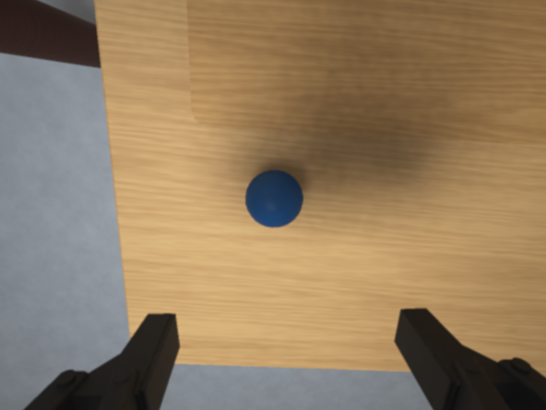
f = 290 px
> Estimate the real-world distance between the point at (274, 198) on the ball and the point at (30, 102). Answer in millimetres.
The point at (274, 198) on the ball and the point at (30, 102) are 880mm apart.
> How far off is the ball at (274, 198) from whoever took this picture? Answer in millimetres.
Seen from the camera, the ball at (274, 198) lies at a depth of 190mm.
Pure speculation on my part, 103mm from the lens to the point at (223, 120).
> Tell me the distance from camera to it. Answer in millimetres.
The depth at the point at (223, 120) is 208mm.
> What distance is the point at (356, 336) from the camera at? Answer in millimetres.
In camera coordinates, the point at (356, 336) has a depth of 294mm.
